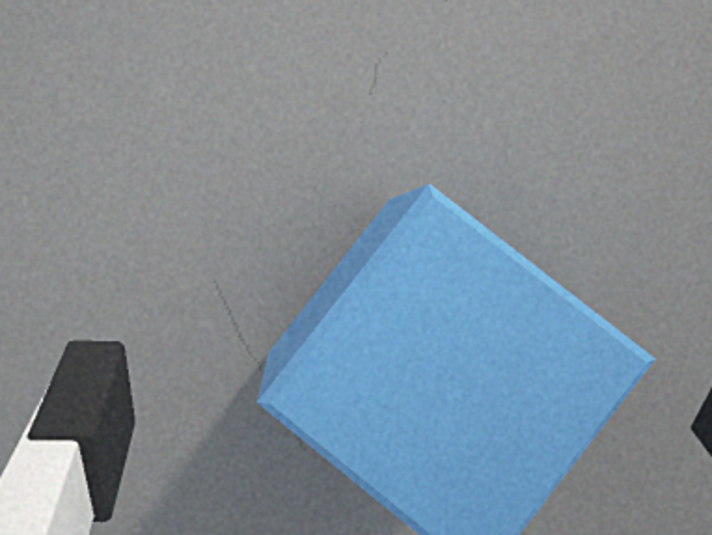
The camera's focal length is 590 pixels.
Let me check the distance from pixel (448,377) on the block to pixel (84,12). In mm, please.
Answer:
109 mm
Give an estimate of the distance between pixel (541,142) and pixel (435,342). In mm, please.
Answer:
65 mm
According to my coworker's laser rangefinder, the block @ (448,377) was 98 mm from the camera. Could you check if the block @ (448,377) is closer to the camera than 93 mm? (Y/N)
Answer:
N
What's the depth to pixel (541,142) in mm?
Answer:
144 mm
